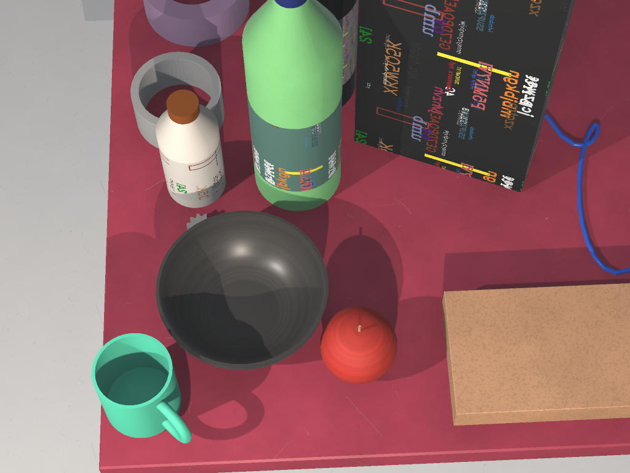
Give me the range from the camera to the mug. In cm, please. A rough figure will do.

126 cm or so.

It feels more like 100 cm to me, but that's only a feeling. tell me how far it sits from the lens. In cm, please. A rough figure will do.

I'd estimate 126 cm.

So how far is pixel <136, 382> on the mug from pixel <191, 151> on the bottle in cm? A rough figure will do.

Roughly 22 cm.

